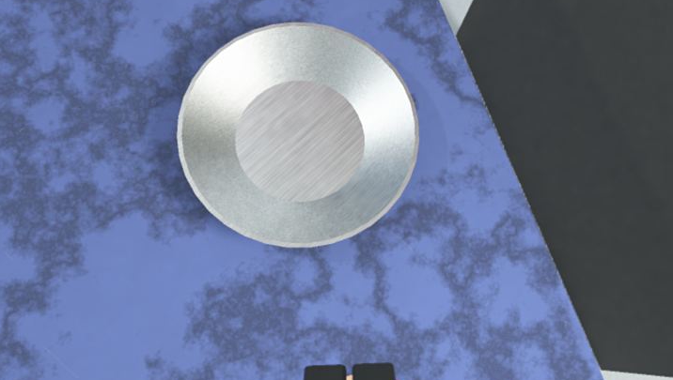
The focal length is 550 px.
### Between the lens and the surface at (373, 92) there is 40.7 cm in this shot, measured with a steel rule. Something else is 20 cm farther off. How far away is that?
60.7 cm

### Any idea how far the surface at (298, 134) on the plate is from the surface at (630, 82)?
around 56.2 cm

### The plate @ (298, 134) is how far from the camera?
around 40.5 cm

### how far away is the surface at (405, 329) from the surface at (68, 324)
around 22.6 cm

